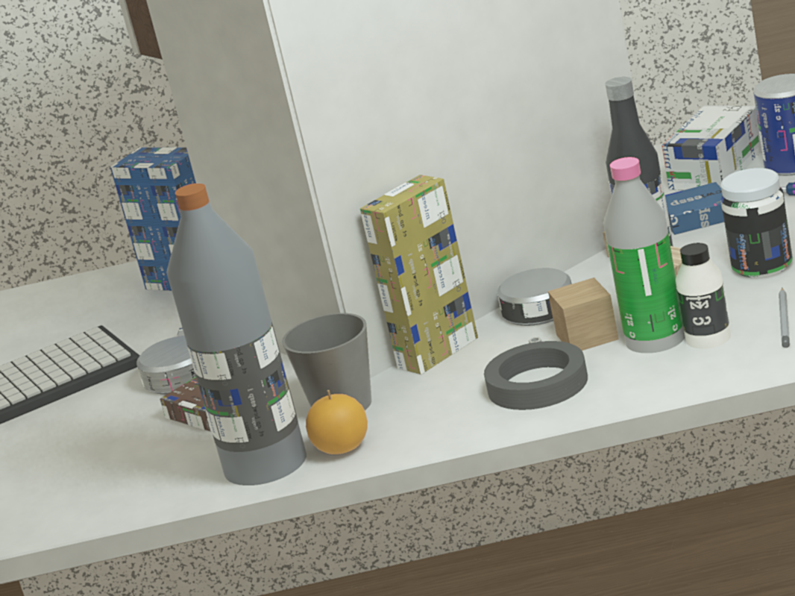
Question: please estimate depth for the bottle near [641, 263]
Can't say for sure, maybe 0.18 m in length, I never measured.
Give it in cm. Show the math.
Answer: Actual size ≈ 21.2 cm
Edges: (623, 158), (657, 351)
Size in pixels = sqrt((657 - 623)^2 + (351 - 158)^2) = 196 px
Focal length ≈ 2010 px
Depth = focal length * actual size / size in pixels = 2010 * 21.2 / 196 = 217.4 cm
